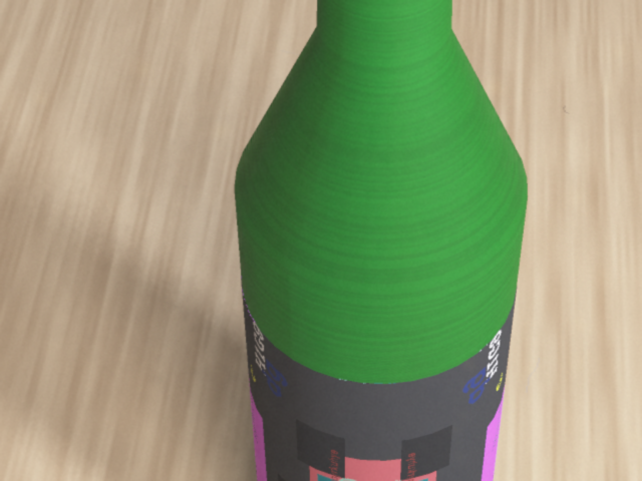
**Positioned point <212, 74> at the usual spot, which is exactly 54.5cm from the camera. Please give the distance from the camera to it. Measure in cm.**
54.5 centimeters.

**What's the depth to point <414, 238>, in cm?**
About 29.4 centimeters.

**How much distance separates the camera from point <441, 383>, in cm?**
About 32.4 centimeters.

